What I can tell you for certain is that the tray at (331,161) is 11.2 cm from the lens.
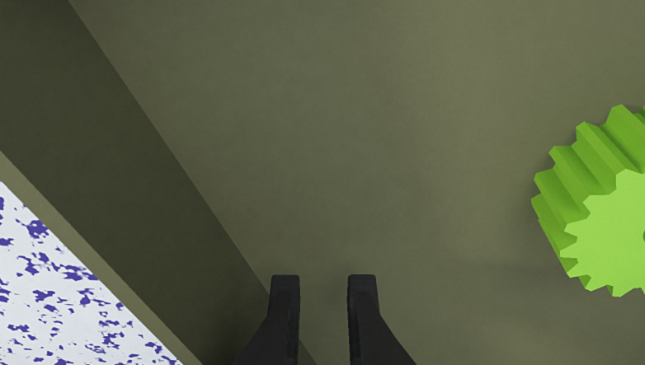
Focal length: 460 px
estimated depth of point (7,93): 7 cm
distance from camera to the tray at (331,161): 11.2 cm
